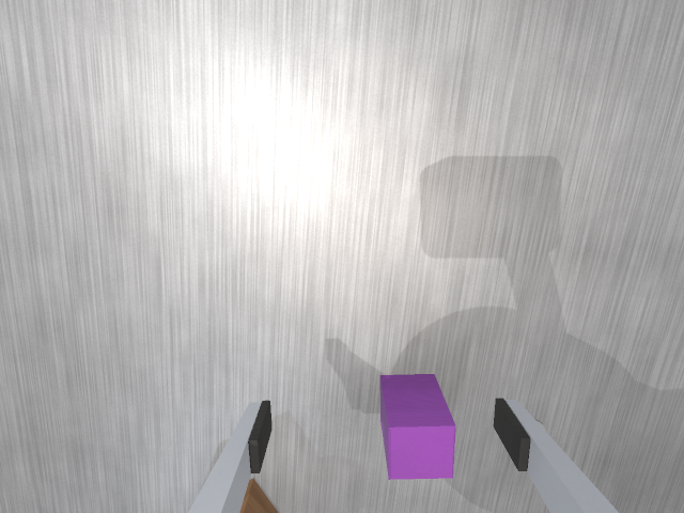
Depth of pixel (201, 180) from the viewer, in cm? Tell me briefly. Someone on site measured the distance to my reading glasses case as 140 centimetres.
Approximately 17.6cm.
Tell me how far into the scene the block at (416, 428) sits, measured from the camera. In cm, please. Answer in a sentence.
Its depth is about 16.1cm.
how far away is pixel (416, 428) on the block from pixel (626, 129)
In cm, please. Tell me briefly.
15.8cm
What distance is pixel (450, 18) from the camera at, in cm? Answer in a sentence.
I'd say 15.9cm.
